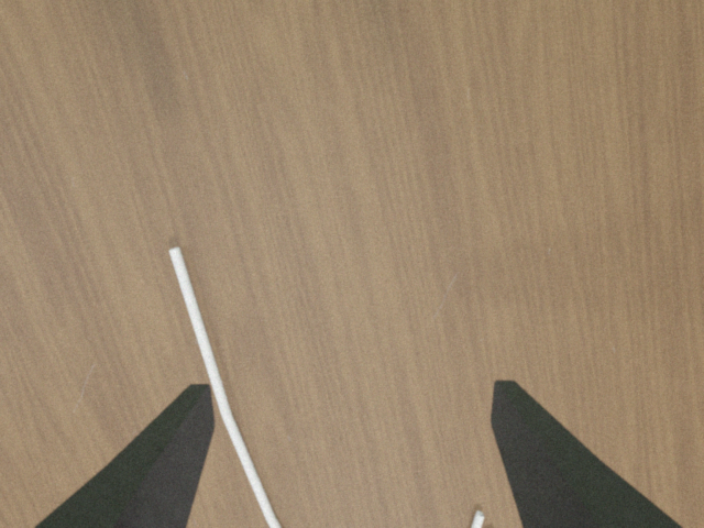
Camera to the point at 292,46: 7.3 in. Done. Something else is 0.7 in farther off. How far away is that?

8 in.

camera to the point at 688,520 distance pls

10.3 in.

